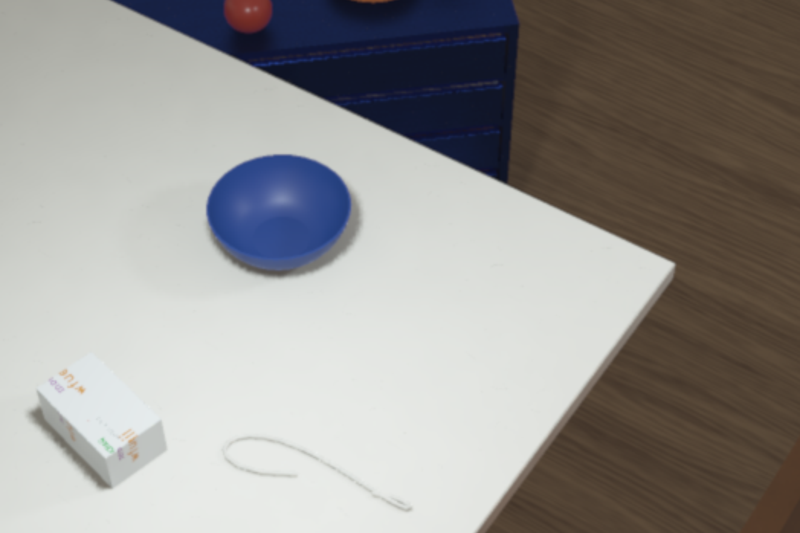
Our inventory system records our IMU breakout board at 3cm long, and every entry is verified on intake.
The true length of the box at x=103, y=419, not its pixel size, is 14cm.
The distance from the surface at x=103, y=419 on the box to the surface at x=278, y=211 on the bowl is 39cm.
